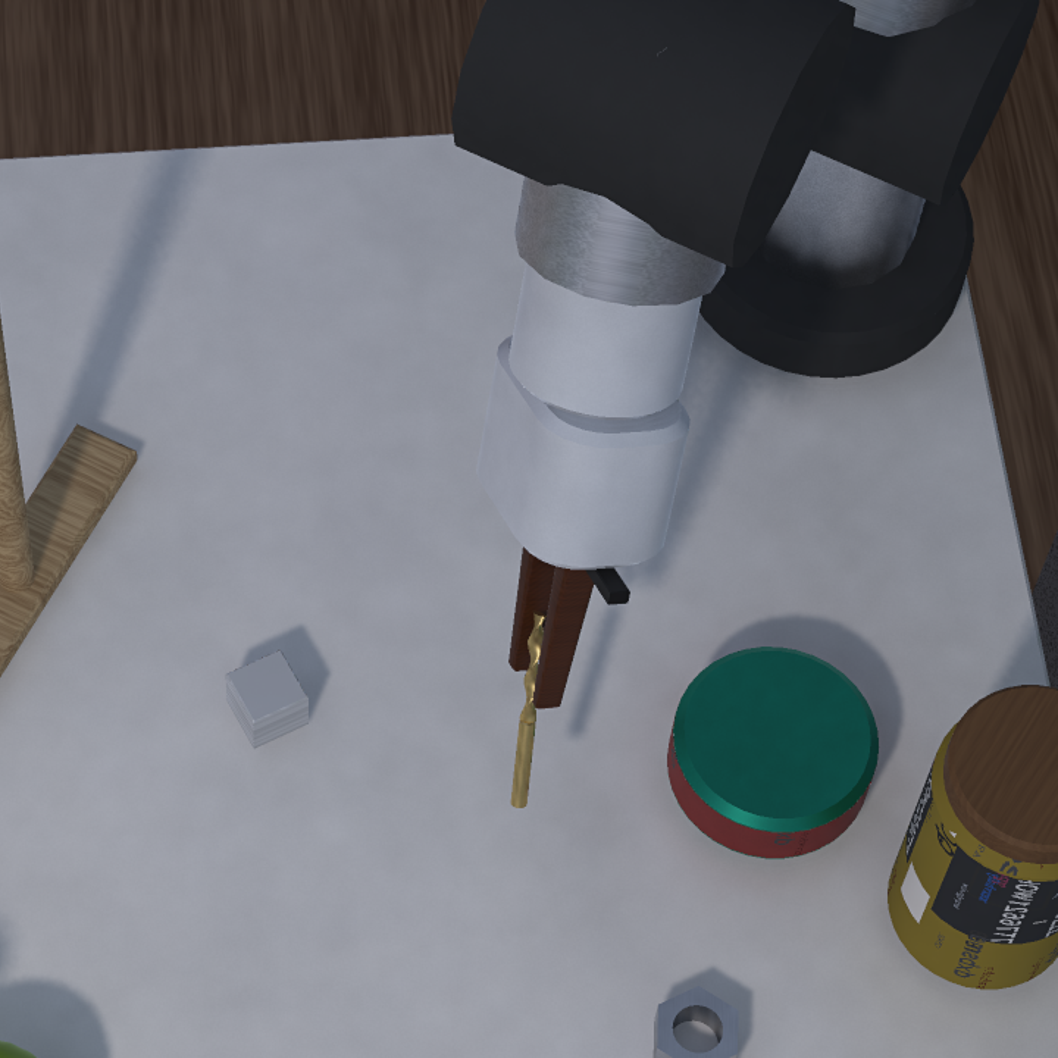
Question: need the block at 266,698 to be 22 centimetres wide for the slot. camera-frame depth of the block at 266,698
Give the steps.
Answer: Actual size ≈ 2.9 cm
Opposite edges: (235, 714), (298, 682)
Size in pixels = √((298 - 235)² + (714 - 682)²) = 71 px
Focal length ≈ 3410 px
Depth = focal length × actual size / size in pixels = 3410 × 2.9 / 71 = 139.3 cm
